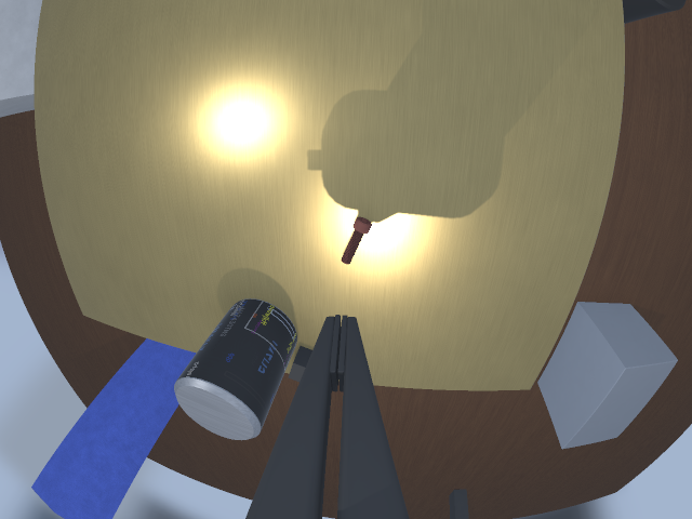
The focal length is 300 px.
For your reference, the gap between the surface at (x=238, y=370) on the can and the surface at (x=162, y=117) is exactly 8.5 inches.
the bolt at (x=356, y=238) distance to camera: 8.6 inches.
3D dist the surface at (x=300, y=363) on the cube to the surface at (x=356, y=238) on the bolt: 5.2 inches.
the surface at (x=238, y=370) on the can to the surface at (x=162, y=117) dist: 8.5 inches.
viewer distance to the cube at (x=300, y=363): 10.5 inches.
